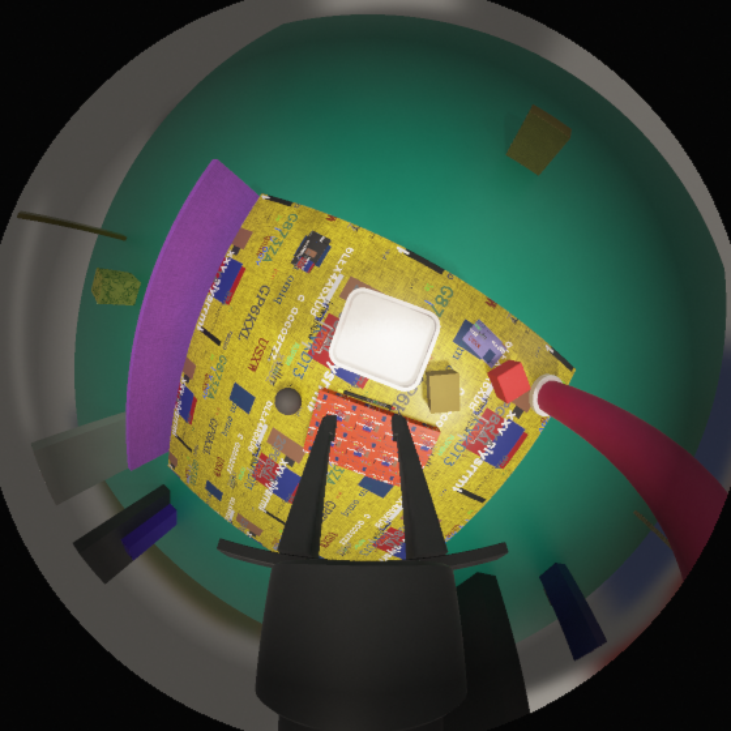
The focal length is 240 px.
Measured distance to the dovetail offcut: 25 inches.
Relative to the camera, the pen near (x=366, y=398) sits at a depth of 18 inches.
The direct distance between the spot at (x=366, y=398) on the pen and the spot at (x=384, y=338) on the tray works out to 5 inches.
